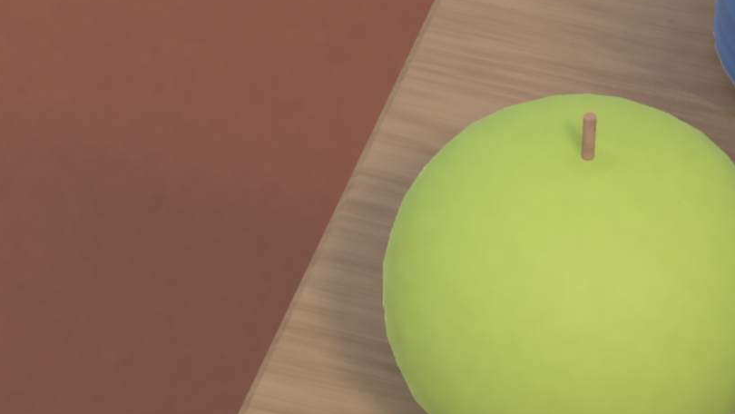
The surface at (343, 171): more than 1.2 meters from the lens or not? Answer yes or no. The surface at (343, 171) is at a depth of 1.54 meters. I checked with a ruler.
yes
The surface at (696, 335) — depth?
about 0.6 meters
